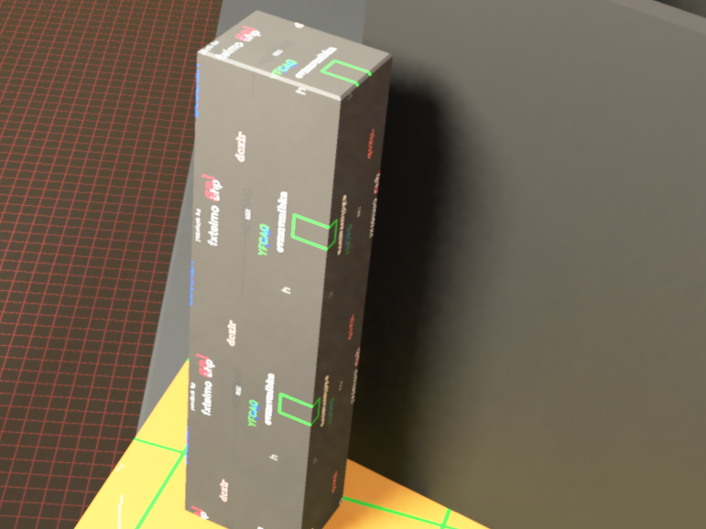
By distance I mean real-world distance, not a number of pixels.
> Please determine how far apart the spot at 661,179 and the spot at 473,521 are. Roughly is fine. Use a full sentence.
Between the spot at 661,179 and the spot at 473,521, the distance is 17 cm.
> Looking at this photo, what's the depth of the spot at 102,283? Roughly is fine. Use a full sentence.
Measured from the camera, the spot at 102,283 is 213 cm away.
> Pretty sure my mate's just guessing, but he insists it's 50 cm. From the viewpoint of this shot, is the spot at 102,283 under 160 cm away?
no
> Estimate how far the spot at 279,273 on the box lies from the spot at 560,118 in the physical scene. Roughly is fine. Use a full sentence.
Between the spot at 279,273 on the box and the spot at 560,118, the distance is 10 cm.
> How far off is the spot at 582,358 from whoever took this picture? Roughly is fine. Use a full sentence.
The distance from the camera to the spot at 582,358 is 50 cm.
